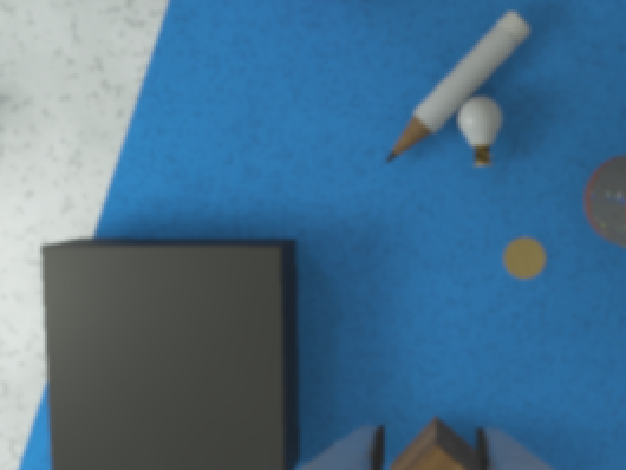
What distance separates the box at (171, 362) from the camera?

about 36.9 centimetres

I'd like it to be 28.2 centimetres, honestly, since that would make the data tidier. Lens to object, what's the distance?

about 36.9 centimetres

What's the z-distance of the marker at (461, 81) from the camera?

about 34.5 centimetres

